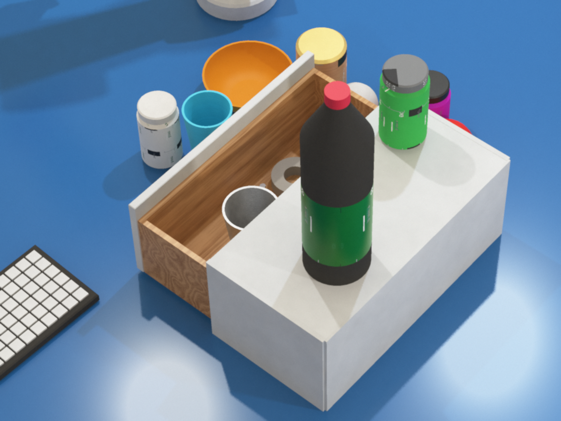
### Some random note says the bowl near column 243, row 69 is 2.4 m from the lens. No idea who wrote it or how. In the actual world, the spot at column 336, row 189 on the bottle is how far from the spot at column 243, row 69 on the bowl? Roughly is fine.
around 0.6 m

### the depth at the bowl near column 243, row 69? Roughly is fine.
around 2.7 m

